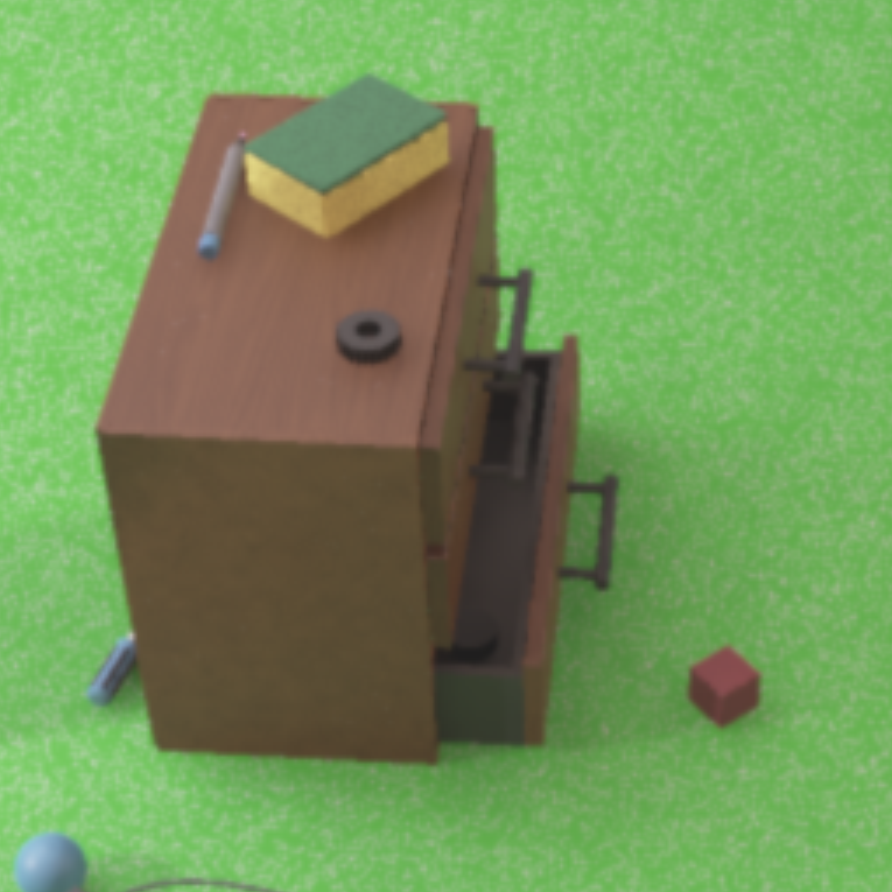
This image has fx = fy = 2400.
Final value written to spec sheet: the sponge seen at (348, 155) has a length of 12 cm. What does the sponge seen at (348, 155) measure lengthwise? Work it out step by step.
Actual span = 12.0 cm, as given
So the length is 12.0 cm.
